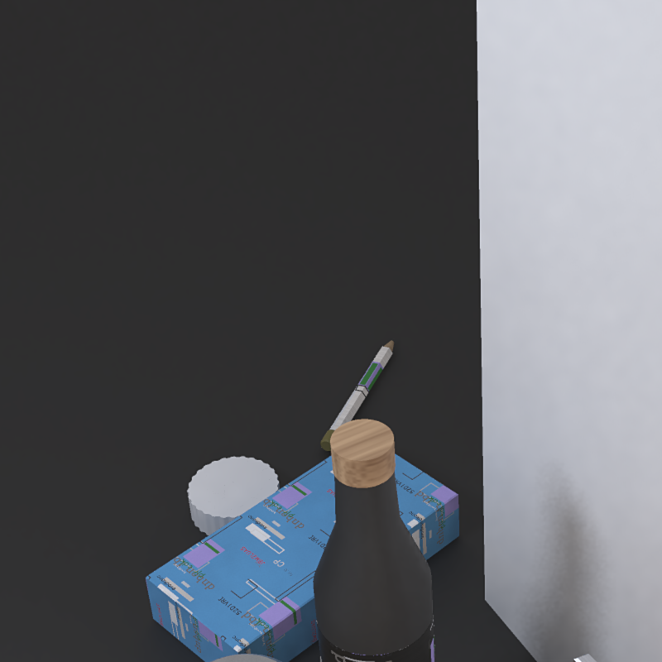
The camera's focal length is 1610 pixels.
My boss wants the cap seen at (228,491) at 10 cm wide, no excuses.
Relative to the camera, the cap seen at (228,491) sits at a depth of 104 cm.
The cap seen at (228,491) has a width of 6 cm.
